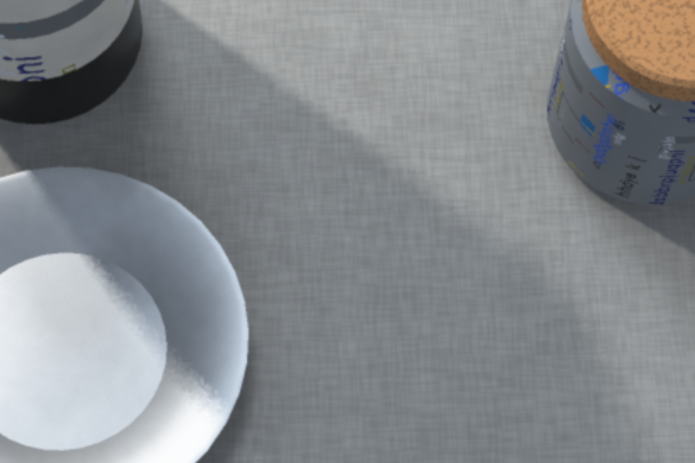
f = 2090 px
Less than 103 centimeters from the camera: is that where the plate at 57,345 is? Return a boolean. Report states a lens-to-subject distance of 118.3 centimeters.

False

